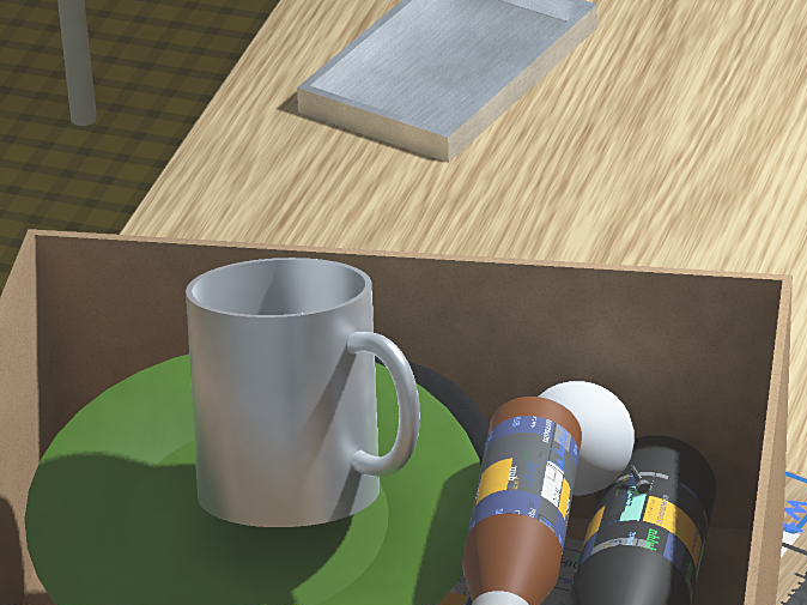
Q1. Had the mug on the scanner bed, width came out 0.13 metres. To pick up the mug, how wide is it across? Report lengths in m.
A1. 0.13

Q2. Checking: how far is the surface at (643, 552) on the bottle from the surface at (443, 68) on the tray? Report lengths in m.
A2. 0.7

